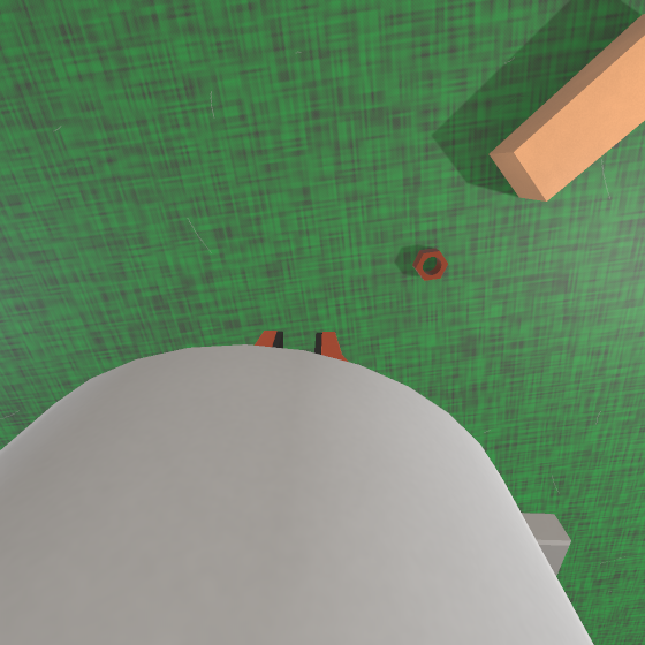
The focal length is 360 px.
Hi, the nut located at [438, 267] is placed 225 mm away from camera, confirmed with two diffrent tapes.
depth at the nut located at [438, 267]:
225 mm
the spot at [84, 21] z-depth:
178 mm
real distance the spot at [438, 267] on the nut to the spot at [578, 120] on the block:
96 mm
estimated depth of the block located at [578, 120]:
175 mm
